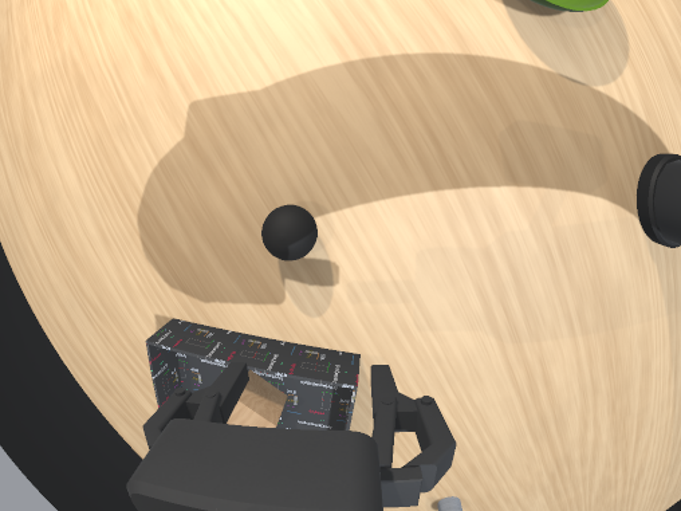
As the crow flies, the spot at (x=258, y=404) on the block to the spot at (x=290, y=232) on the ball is 14.9 cm.
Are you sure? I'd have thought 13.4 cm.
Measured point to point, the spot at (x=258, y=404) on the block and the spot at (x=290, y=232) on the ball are 14.9 cm apart.
